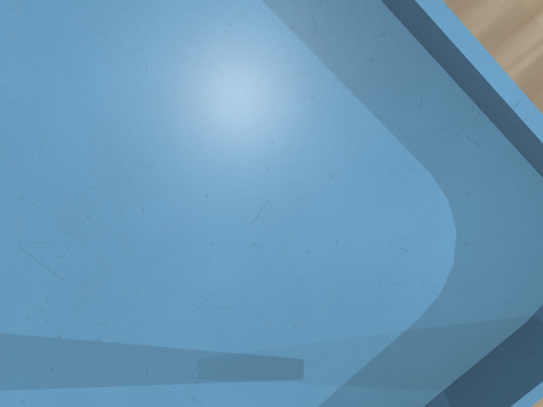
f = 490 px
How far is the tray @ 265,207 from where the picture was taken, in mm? Approx. 112 millimetres
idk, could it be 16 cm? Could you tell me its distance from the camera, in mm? Approx. 112 millimetres
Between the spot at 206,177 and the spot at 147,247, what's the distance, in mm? Approx. 22 millimetres
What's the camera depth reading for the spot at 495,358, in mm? Approx. 120 millimetres
